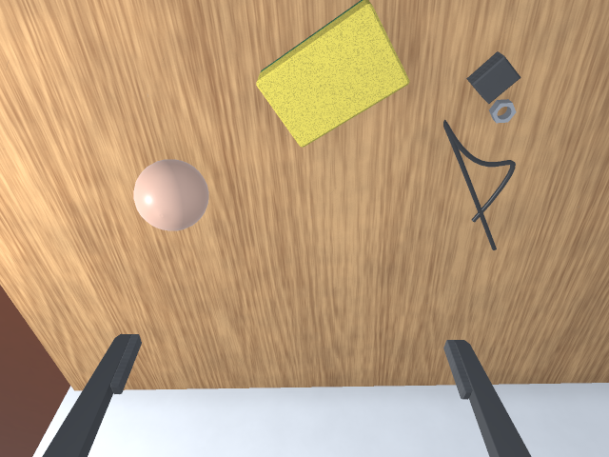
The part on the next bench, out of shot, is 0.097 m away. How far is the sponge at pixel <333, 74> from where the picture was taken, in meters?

0.345 m

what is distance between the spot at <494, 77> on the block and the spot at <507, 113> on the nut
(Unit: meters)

0.05 m

